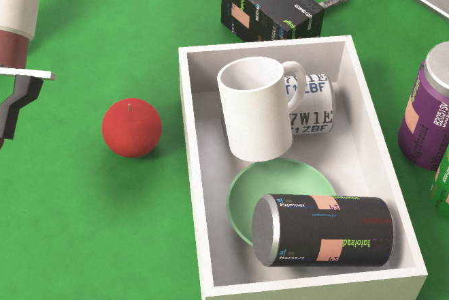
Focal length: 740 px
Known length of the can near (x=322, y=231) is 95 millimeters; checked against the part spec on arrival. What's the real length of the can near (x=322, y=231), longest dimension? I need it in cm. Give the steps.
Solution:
True size ≈ 9.5 cm (as stated)
So the length is 9.5 cm.
